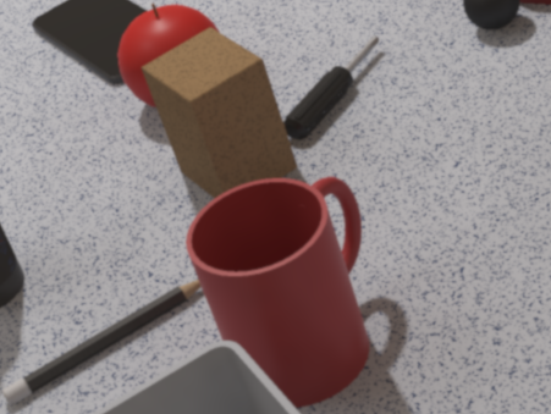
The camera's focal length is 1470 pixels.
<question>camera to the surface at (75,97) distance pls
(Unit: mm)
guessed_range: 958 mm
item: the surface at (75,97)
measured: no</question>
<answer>1126 mm</answer>
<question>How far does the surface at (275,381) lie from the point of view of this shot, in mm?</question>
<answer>801 mm</answer>
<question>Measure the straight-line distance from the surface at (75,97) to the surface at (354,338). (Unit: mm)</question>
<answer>404 mm</answer>
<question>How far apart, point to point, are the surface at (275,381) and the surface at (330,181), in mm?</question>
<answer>114 mm</answer>
